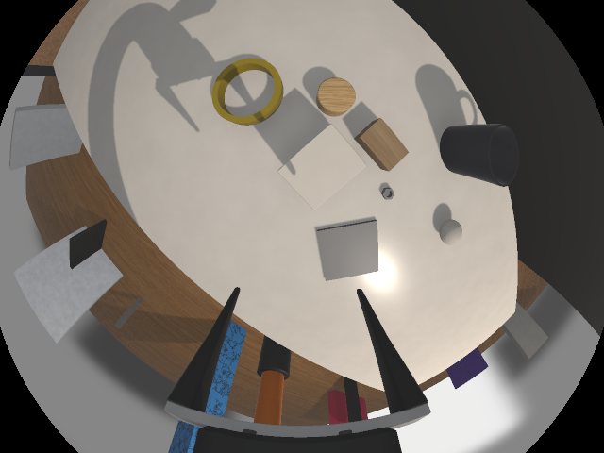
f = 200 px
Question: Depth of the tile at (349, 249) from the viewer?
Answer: ~29.5cm

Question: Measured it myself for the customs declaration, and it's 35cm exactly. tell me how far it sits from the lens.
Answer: 35cm

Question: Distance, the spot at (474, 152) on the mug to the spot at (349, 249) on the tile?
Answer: ~27cm

